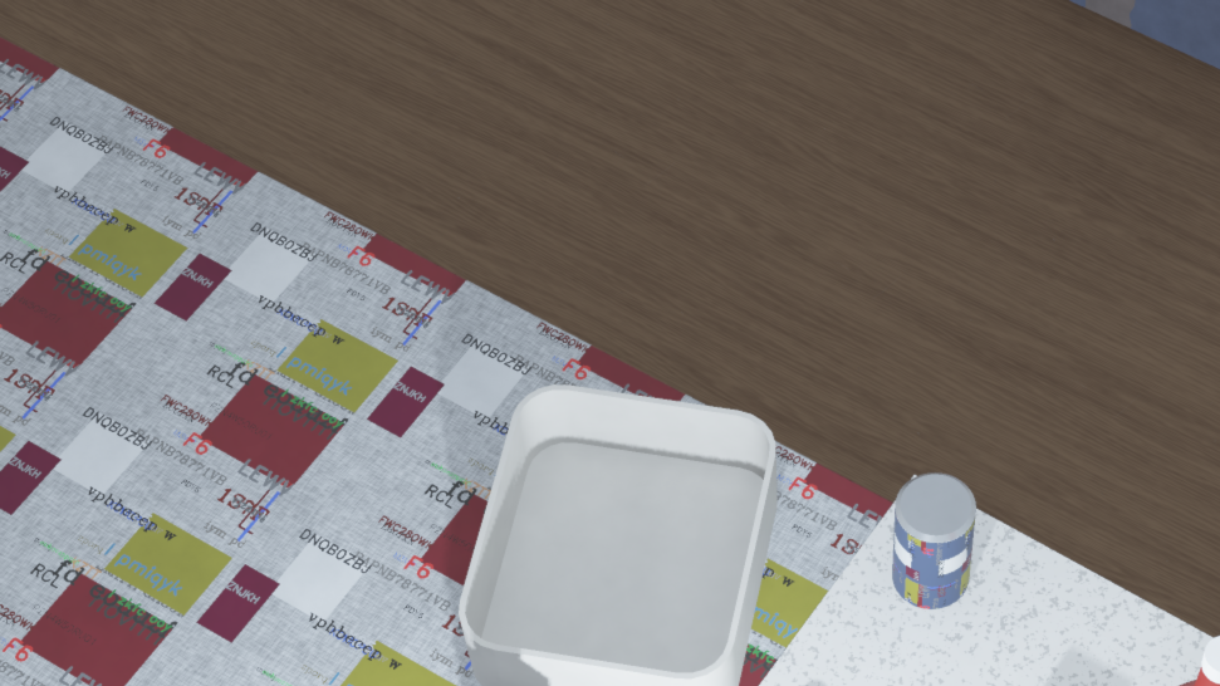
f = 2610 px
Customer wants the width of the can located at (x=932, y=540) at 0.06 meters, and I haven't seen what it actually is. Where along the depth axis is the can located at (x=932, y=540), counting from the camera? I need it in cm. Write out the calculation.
Real size ≈ 6.4 cm
Endpoints: (893, 538), (971, 543)
Apparent size = √((971 − 893)² + (543 − 538)²) = 78 px
Distance = focal length × real size ÷ apparent size = 2610 × 6.4 ÷ 78 = 214.2 cm
